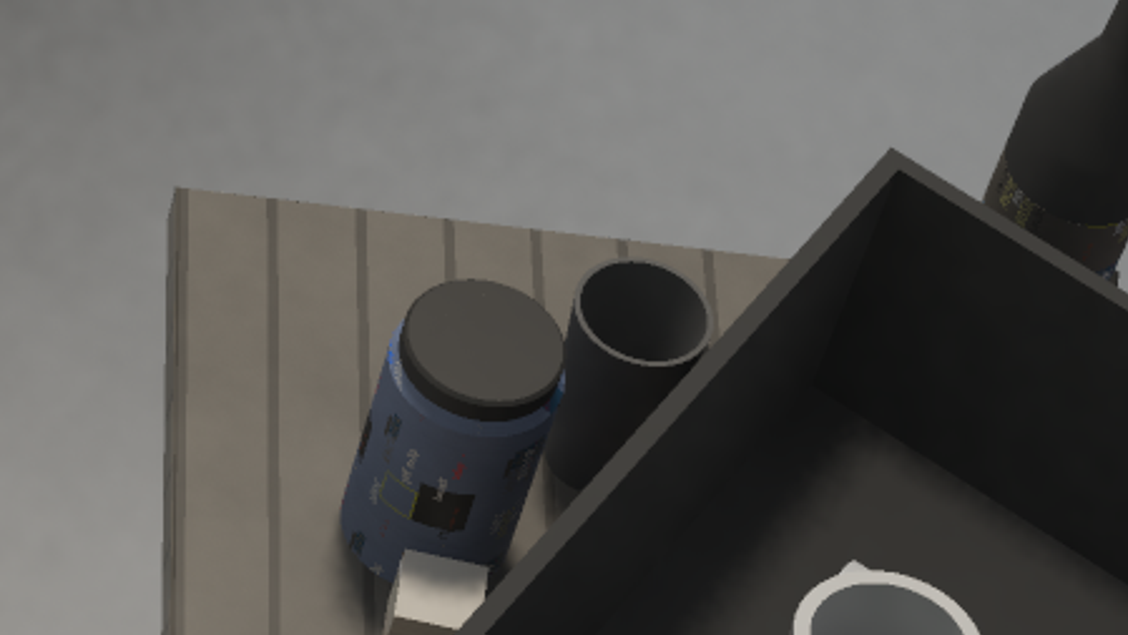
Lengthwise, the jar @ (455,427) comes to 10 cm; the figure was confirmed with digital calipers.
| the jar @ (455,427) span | 10 cm. |
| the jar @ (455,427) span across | 6 cm. |
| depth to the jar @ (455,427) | 166 cm. |
